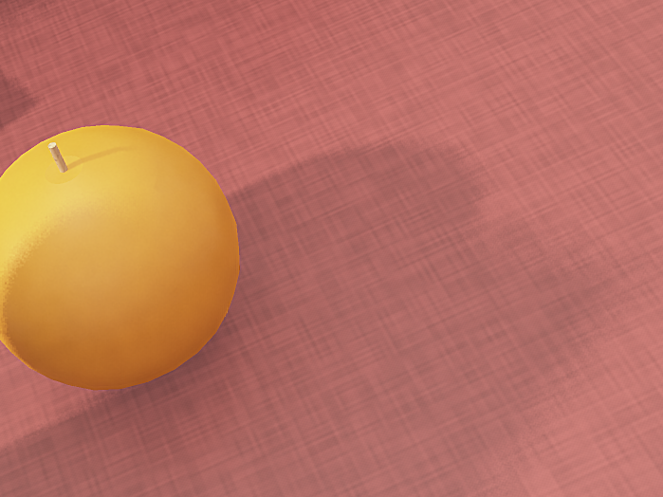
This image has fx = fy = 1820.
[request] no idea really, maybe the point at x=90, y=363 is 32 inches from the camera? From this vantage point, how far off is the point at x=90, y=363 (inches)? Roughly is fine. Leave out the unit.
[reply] 21
